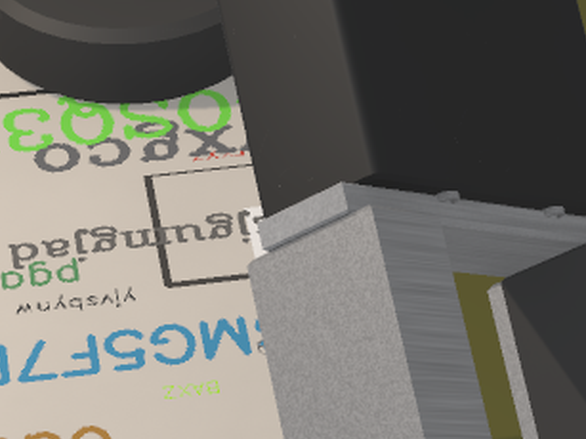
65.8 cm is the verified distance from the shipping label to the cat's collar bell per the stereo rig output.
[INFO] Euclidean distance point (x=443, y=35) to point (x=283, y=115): 3.9 cm
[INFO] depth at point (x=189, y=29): 98.2 cm
